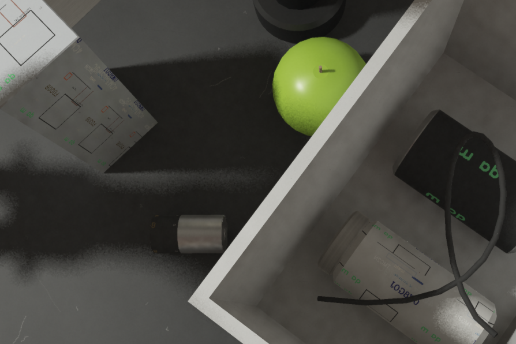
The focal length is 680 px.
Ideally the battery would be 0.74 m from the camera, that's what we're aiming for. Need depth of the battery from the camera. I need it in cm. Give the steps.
Actual size ≈ 3.2 cm
Endpoints: (188, 215), (188, 253)
Size in pixels = 253 - 215 = 38 px
Depth = focal length × actual size / size in pixels = 680 × 3.2 / 38 = 57.3 cm
